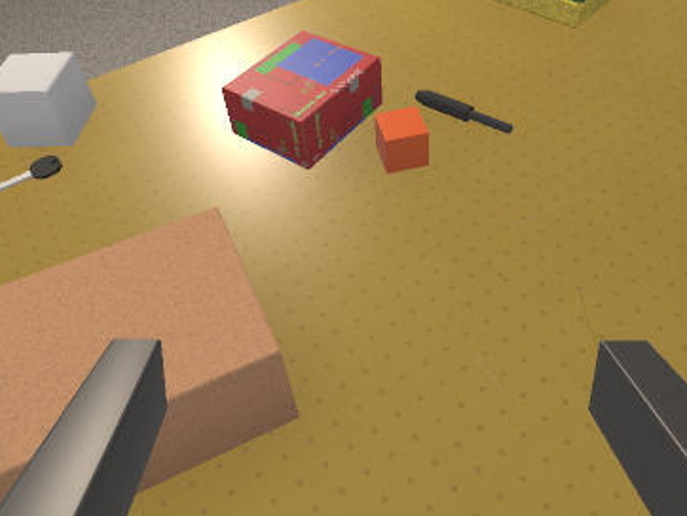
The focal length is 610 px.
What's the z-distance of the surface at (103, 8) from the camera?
About 2138 mm
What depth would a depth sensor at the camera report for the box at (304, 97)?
About 367 mm
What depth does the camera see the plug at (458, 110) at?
About 395 mm
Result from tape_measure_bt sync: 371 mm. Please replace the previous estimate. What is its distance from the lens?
371 mm
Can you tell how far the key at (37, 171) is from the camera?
About 374 mm
